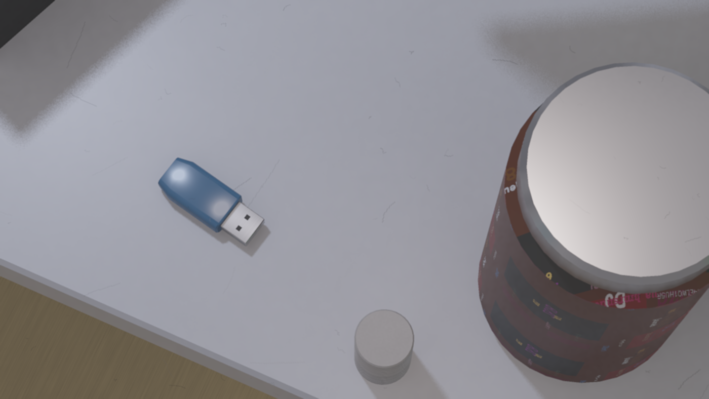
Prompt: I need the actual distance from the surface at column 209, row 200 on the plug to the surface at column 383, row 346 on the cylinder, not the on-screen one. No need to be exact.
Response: About 9 centimeters.

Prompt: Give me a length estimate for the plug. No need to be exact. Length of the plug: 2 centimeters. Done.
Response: 2 centimeters.

